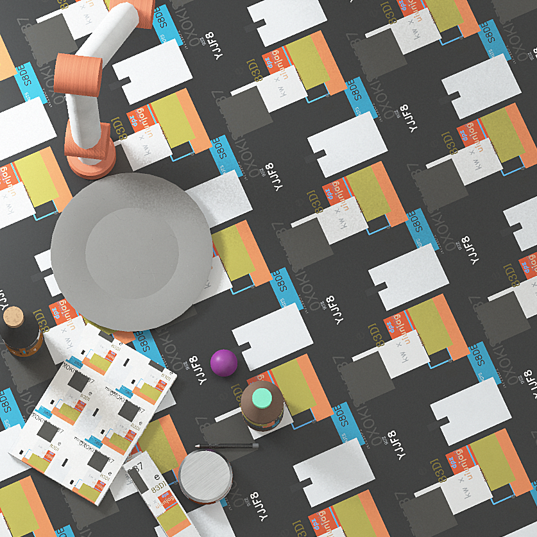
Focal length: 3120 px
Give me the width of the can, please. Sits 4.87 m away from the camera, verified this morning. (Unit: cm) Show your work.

Distance from the camera ~ 487.0 cm (given)
Endpoints: (179, 483), (232, 470)
Apparent size = sqrt((232 - 179)**2 + (483 - 470)**2) = 55 px
True size = distance from the camera * apparent size / focal length = 487.0 * 55 / 3120 = 8.6 cm
